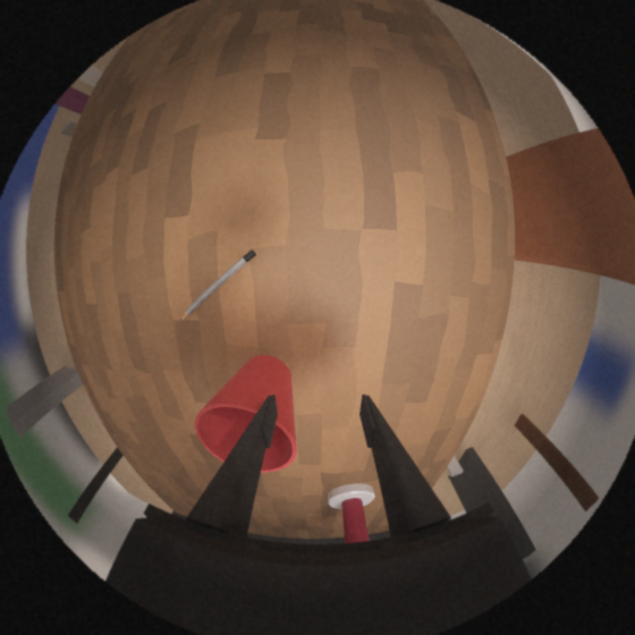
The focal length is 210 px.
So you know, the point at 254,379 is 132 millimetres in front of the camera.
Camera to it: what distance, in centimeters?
13.2 centimetres
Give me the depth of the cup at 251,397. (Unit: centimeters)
approximately 11 centimetres
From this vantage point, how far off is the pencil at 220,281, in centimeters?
approximately 15.6 centimetres
